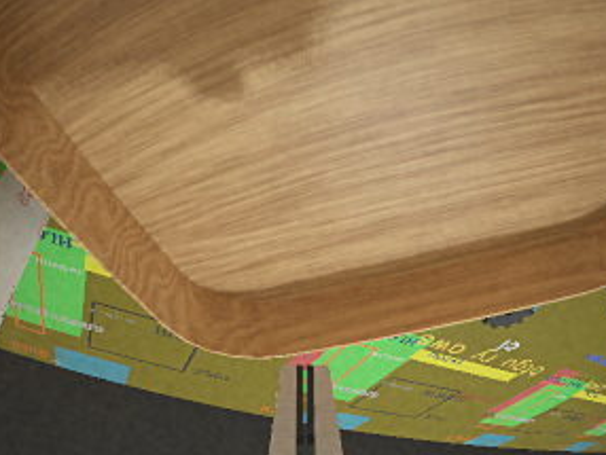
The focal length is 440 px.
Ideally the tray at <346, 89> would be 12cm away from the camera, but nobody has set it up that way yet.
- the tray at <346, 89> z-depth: 16.4cm.
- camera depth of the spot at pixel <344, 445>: 60.9cm.
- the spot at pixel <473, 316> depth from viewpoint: 20.7cm.
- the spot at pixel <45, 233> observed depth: 22cm.
